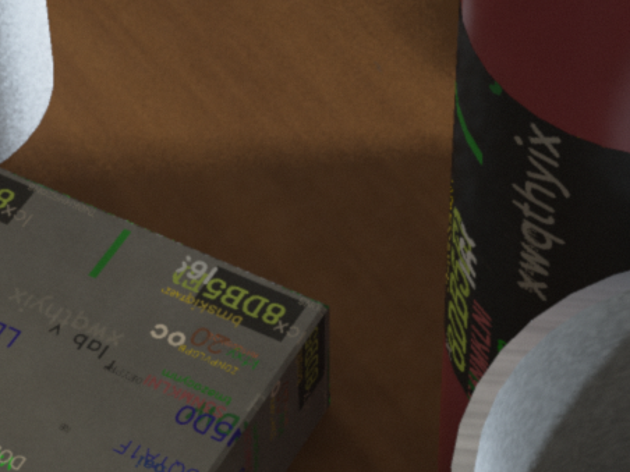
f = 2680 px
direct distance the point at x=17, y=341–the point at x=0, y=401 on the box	1.2 cm.
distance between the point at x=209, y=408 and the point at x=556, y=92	10.6 cm.
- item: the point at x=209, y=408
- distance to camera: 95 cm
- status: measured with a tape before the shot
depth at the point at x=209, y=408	95 cm.
